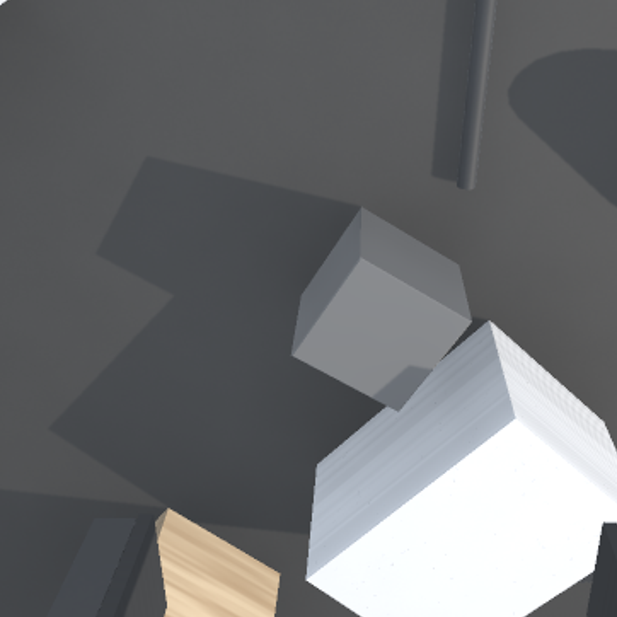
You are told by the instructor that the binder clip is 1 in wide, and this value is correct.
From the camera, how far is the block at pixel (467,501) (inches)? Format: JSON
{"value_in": 7}

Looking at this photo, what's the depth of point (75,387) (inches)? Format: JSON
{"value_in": 9}

